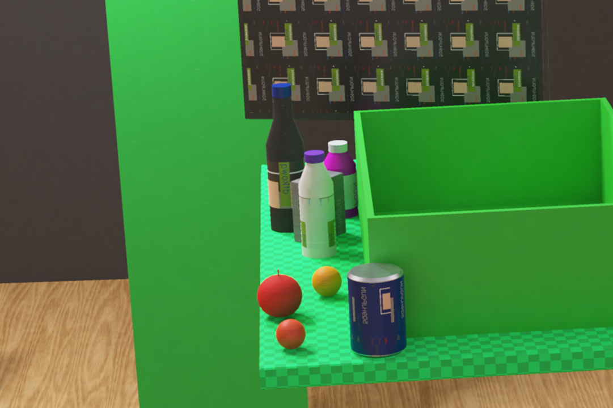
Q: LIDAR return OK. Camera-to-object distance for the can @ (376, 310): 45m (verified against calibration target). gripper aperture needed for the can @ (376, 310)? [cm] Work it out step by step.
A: 45m can't be right, so I'll go by the picture.
Depth ≈ 273.7 cm
Endpoints: (349, 311), (405, 309)
Size in the image = √((405 − 349)² + (311 − 309)²) = 56 px
Focal length ≈ 2100 px
Physical size = depth × size in the image ÷ focal length = 273.7 × 56 ÷ 2100 = 7.3 cm
